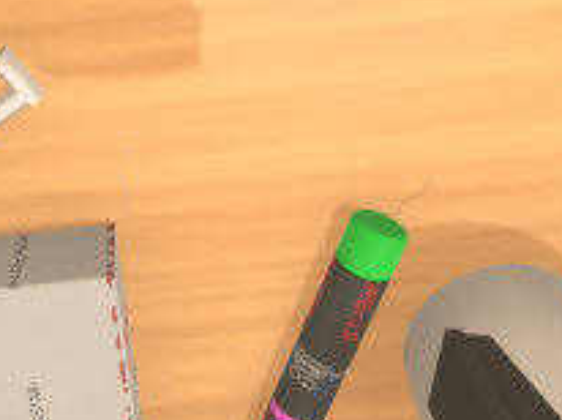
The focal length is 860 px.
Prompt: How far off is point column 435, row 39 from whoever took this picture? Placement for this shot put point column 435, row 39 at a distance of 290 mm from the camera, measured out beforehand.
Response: It's 290 mm away.

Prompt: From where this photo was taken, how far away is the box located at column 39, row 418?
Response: The depth is 297 mm.

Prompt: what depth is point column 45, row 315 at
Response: The depth is 276 mm.

